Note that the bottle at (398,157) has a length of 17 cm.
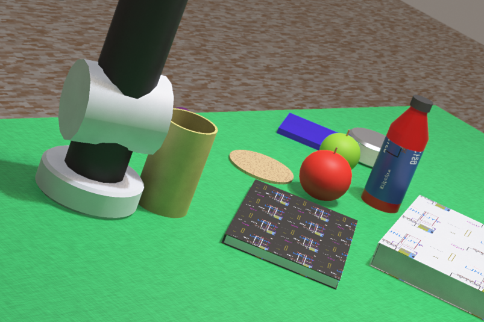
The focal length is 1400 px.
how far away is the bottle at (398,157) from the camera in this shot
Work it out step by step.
Real size: about 17.0 cm (given)
Endpoints: (377, 208), (424, 97)
Size in pixels = sqrt((424 - 377)^2 + (208 - 97)^2) = 121 px
Distance from the camera = focal length * real size / size in pixels = 1400 * 17.0 / 121 = 196.7 cm
